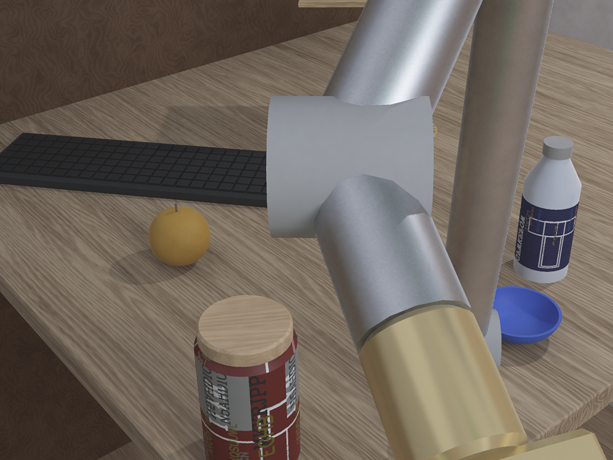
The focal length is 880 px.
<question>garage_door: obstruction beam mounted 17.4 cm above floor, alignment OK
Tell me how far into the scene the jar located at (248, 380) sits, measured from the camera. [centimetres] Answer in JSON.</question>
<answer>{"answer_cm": 65.6}</answer>
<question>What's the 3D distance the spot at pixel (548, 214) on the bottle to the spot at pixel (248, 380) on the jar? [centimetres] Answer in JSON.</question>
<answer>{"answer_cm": 41}</answer>
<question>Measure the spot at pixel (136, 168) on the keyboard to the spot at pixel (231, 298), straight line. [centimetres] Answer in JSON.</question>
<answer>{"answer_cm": 50.6}</answer>
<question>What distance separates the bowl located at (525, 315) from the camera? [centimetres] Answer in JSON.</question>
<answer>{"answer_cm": 90}</answer>
